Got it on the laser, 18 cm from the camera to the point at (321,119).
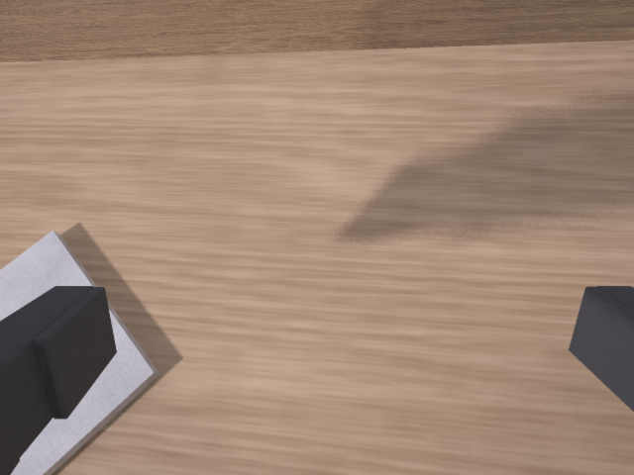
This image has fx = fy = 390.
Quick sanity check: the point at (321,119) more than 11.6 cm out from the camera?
yes
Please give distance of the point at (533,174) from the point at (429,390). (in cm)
around 9.4 cm
